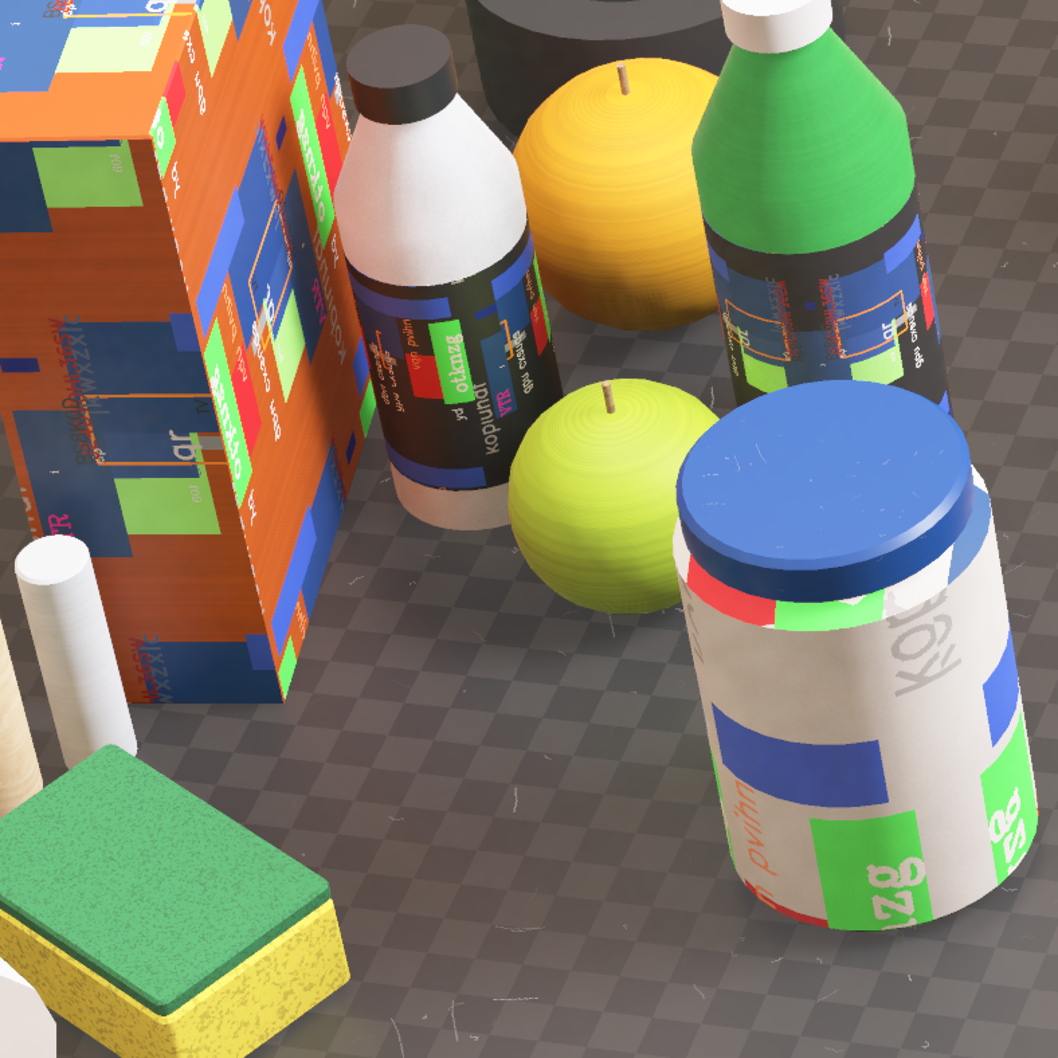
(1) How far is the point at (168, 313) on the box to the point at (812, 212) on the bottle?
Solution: Approx. 0.18 metres
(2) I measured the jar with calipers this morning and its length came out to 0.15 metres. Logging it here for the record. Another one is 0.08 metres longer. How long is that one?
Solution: 0.23 metres
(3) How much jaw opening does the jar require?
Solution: Approx. 0.08 metres
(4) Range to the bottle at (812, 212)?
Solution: Approx. 2.19 metres
